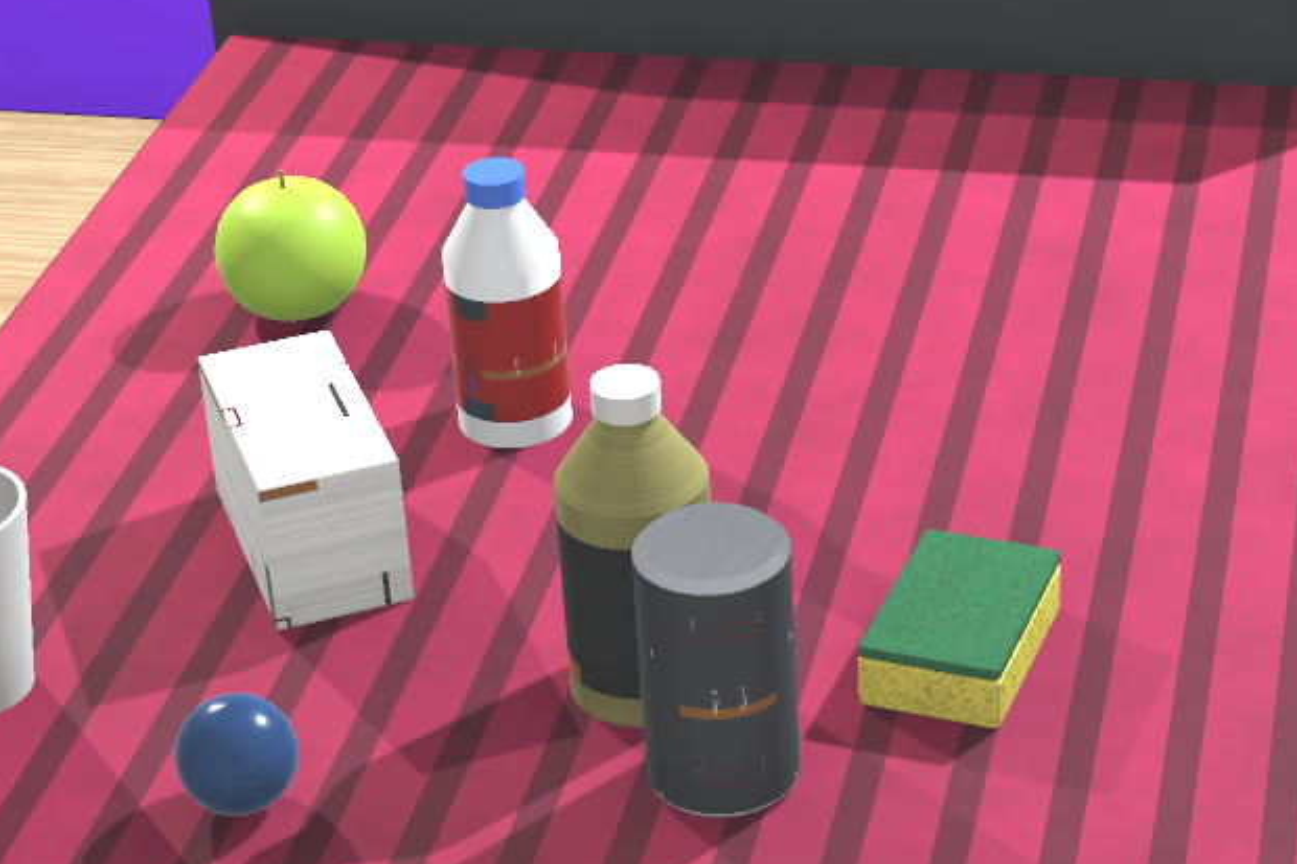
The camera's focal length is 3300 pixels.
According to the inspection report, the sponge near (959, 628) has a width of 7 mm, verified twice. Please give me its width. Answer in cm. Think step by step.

7 mm can't be right, so I'll go by the picture.
Distance ≈ 147.4 cm
Endpoints: (877, 612), (1040, 642)
Size in the image = √((1040 - 877)² + (642 - 612)²) = 166 px
True size = distance × size in the image / focal length = 147.4 × 166 / 3300 = 7.4 cm
